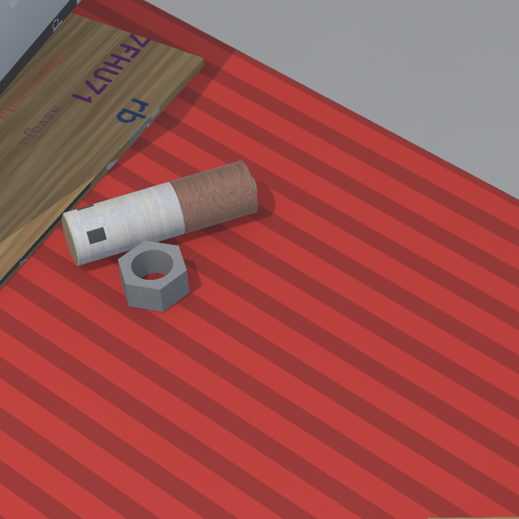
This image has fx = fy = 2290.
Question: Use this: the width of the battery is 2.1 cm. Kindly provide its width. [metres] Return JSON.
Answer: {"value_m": 0.021}

